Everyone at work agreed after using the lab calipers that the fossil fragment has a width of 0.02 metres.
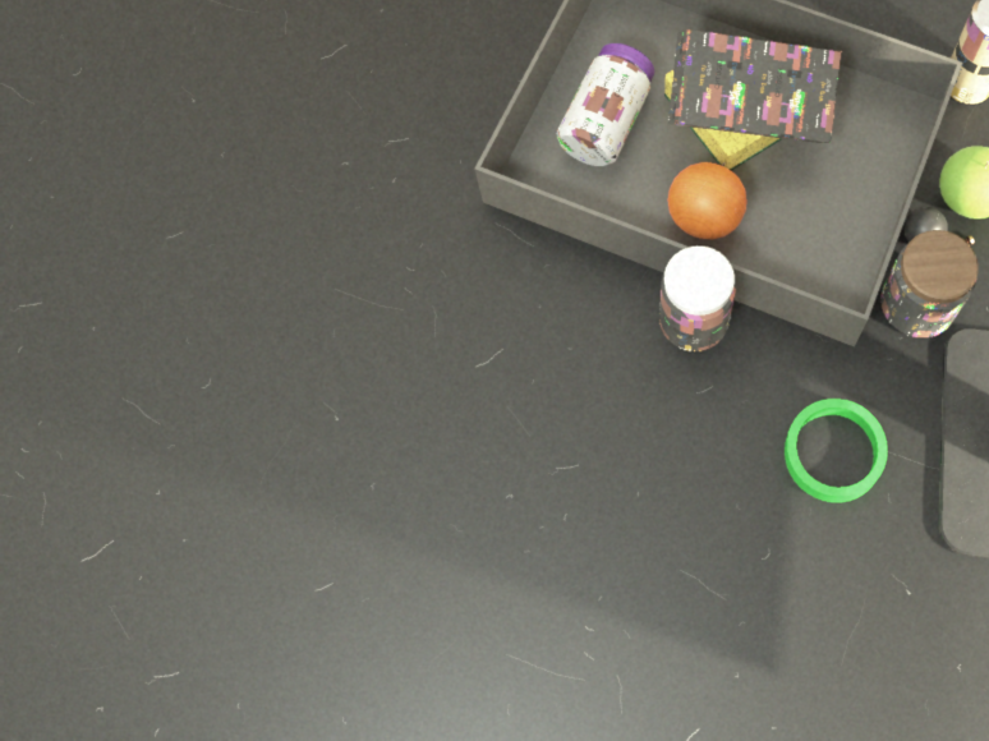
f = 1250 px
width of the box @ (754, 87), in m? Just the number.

0.09

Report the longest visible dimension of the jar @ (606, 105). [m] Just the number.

0.13

